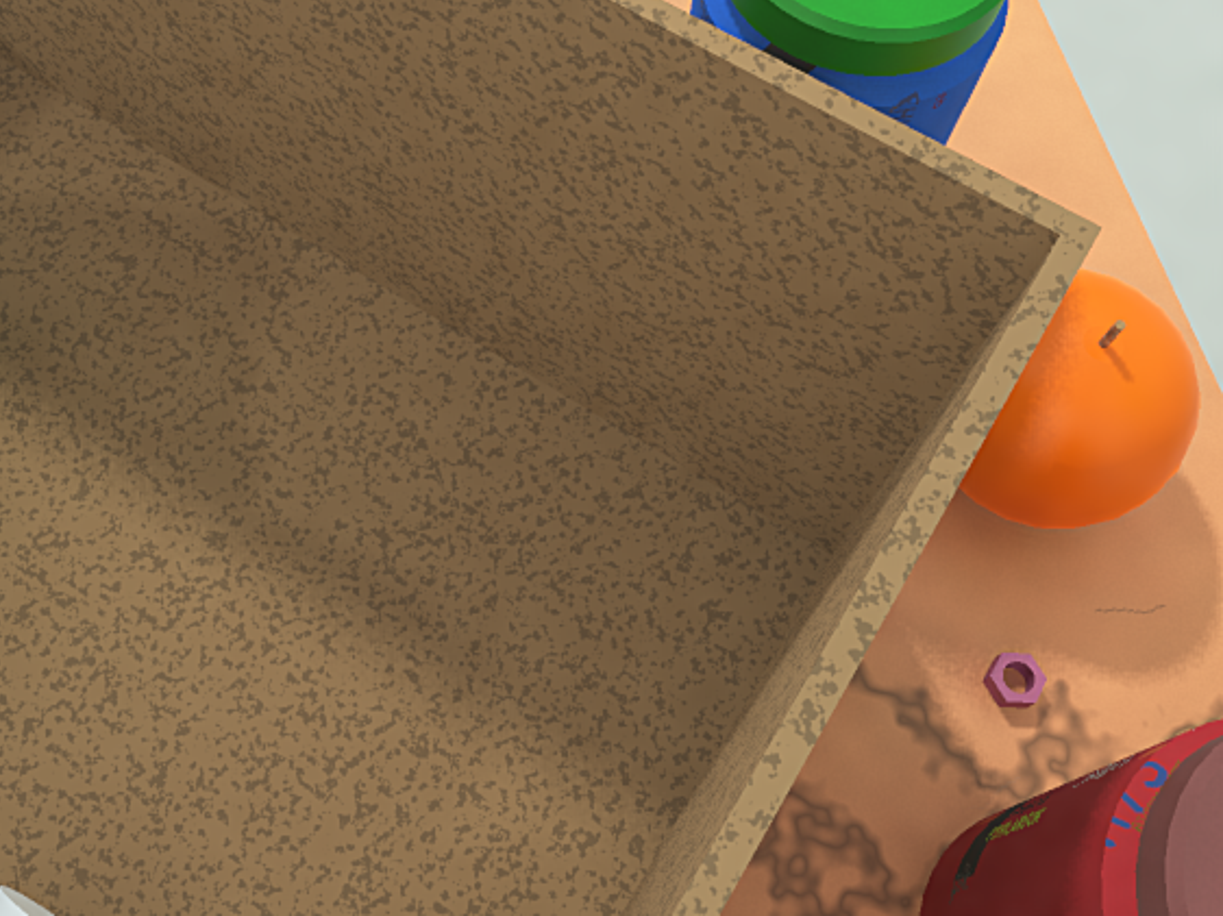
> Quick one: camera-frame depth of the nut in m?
0.362 m
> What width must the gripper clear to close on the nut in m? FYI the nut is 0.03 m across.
0.03 m
